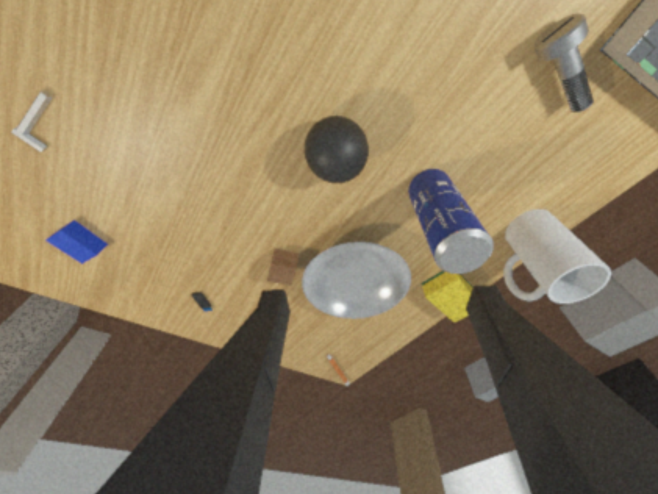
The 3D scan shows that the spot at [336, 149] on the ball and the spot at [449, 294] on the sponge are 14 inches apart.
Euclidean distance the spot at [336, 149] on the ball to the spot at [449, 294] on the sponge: 14 inches.
